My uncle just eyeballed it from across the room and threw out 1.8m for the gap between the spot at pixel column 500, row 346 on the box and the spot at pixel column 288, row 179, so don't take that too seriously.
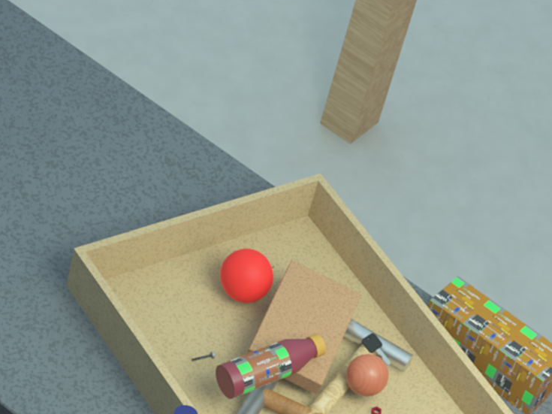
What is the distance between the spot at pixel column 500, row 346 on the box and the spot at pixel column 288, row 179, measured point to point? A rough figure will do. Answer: 1.7m or so.
